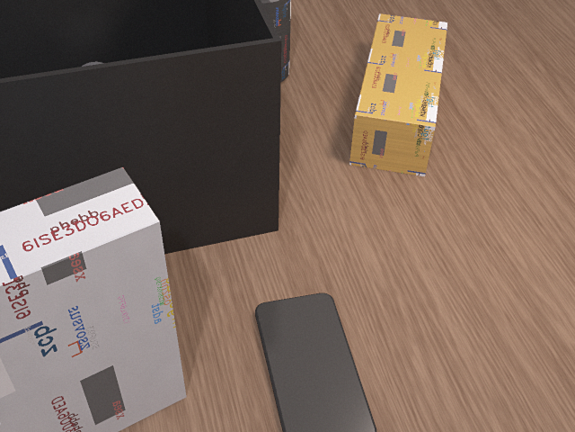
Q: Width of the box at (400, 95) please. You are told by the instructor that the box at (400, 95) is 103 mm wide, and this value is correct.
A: 103 mm
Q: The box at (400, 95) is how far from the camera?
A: The camera is 992 mm from the box at (400, 95).
